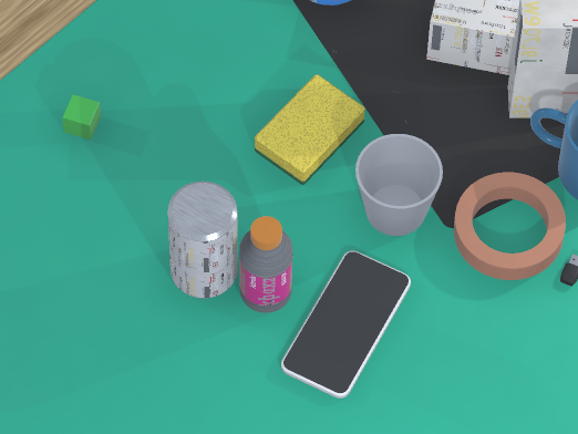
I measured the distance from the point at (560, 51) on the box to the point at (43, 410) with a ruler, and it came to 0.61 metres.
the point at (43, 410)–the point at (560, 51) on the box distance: 0.61 metres.
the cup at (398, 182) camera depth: 3.03 metres.
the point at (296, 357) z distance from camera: 2.93 metres.
